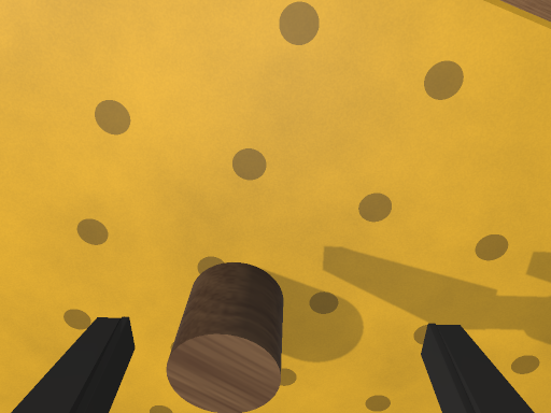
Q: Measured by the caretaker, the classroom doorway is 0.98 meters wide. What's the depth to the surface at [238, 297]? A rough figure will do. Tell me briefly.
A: 0.17 meters.
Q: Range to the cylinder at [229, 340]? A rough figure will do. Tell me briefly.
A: I'd estimate 0.15 meters.
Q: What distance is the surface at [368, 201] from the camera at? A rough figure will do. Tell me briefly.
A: It's 0.17 meters away.
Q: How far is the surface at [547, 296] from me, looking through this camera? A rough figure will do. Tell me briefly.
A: 0.19 meters.
